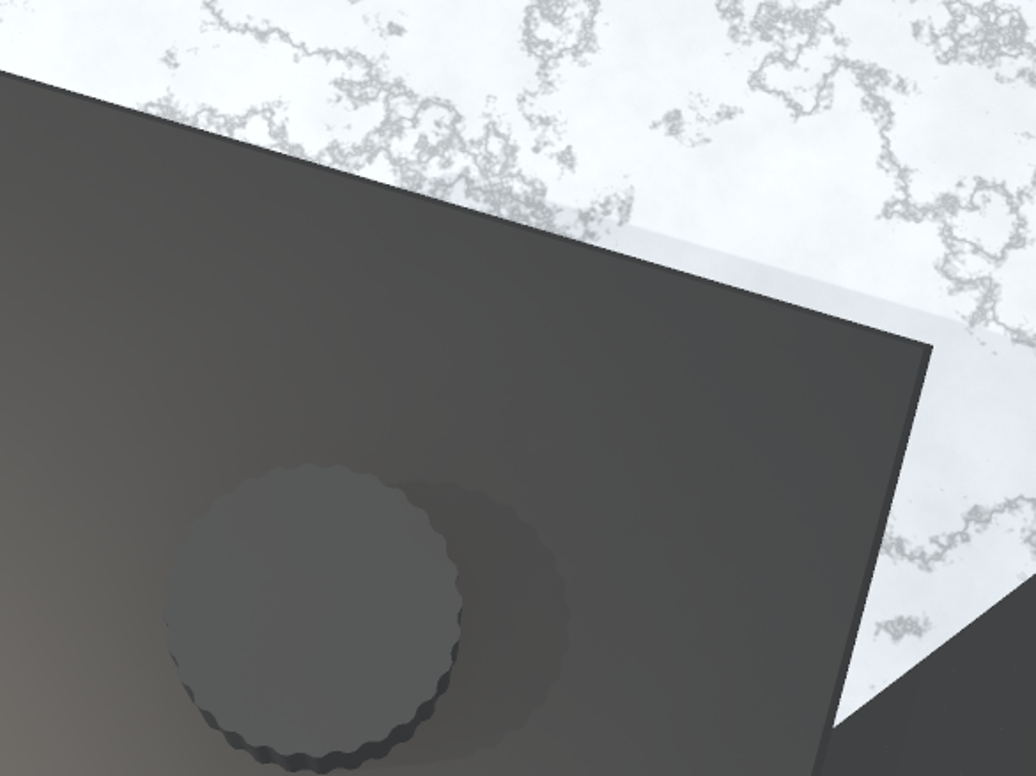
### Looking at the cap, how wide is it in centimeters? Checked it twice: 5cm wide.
5cm

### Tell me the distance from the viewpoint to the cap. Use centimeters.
38.6cm

